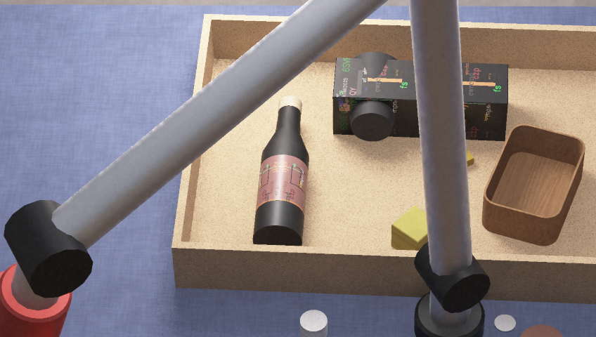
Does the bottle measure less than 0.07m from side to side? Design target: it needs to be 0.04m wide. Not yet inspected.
yes
